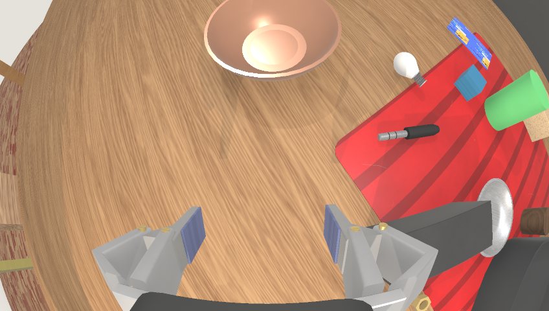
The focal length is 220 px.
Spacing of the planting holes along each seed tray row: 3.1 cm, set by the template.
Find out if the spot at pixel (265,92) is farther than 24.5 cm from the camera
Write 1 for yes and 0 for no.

0

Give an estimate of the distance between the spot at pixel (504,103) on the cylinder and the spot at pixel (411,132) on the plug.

about 14.7 cm

